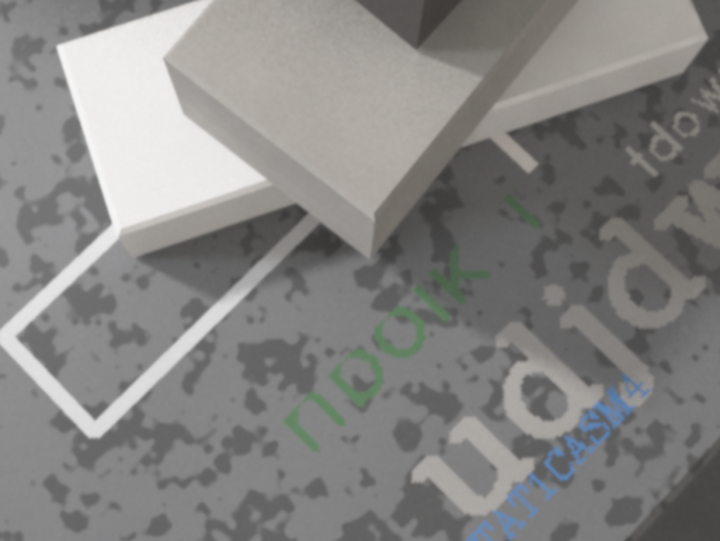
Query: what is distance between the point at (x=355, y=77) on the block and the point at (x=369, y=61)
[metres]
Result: 0.004 m
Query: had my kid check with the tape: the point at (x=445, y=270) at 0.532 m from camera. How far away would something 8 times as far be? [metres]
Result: 4.256 m
